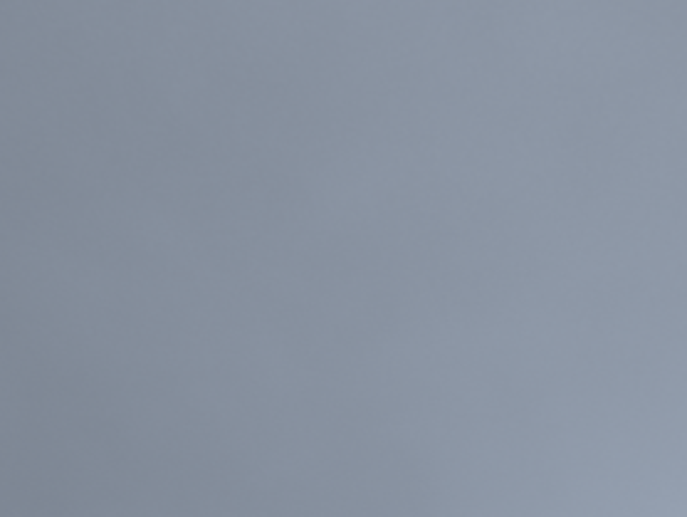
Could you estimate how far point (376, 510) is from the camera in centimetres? 18.1
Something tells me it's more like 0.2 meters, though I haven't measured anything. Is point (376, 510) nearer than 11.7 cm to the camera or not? nope
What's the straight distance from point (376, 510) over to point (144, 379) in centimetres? 4.6
